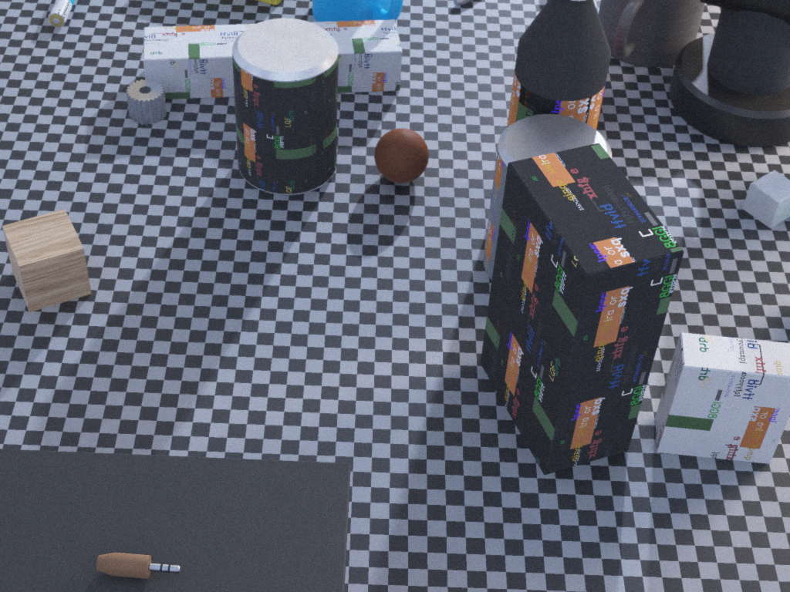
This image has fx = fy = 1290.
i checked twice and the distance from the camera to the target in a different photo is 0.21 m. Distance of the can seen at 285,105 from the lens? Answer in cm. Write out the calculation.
Real span ≈ 7.2 cm
Endpoints: (235, 107), (337, 107)
Apparent span = 337 - 235 = 102 px
Distance = focal length × real span / apparent span = 1290 × 7.2 / 102 = 91.1 cm
